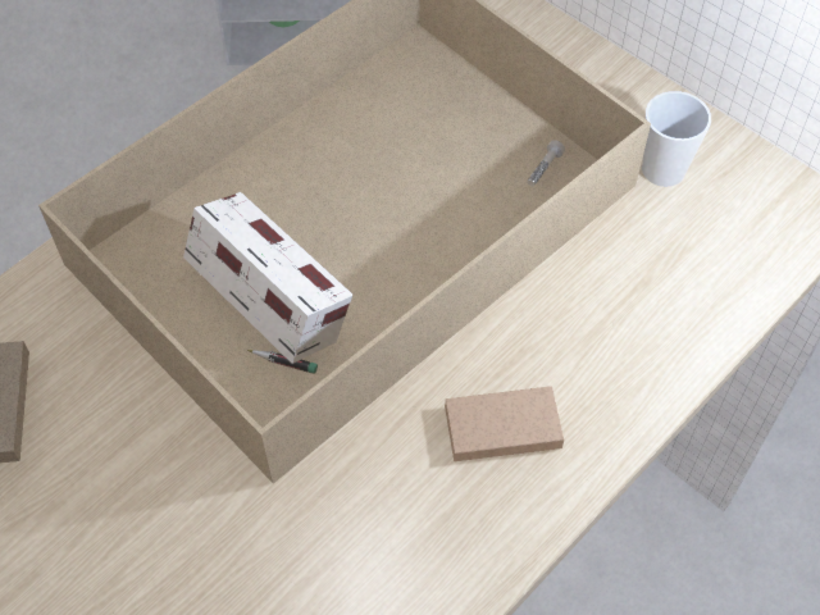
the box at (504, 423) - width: 0.07 m.
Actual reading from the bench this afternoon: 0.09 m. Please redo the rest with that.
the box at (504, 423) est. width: 0.09 m.
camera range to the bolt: 1.95 m.
